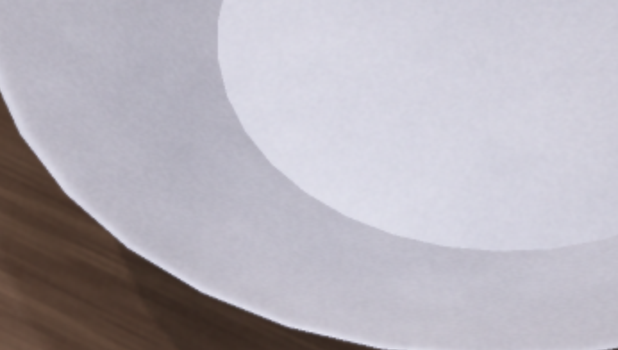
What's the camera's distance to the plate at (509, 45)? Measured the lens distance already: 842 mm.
It's 842 mm, as stated.
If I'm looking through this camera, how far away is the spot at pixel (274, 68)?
The depth is 841 mm.
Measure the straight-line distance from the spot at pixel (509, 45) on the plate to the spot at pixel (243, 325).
73 mm
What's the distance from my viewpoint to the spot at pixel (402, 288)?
795 mm.
